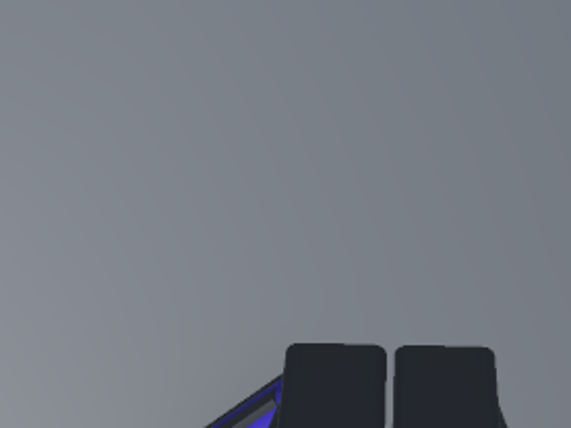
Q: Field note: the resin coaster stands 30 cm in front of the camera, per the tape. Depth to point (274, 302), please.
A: 24.9 cm
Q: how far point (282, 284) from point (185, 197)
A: 2.9 cm
